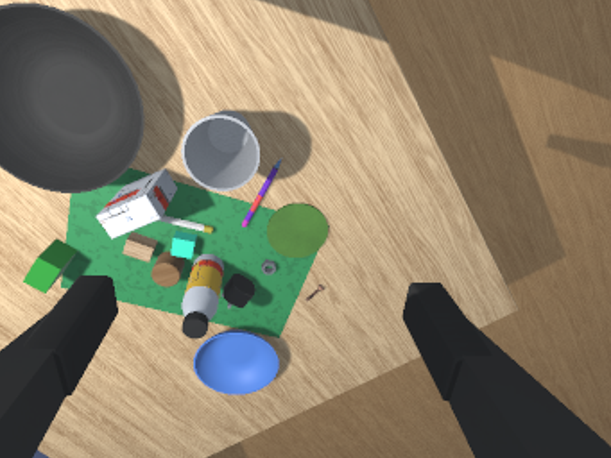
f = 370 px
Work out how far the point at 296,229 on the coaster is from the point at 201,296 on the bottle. 159 mm
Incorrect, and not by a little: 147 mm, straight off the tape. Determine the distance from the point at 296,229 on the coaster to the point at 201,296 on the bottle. 147 mm
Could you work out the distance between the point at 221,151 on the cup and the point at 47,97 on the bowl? 194 mm
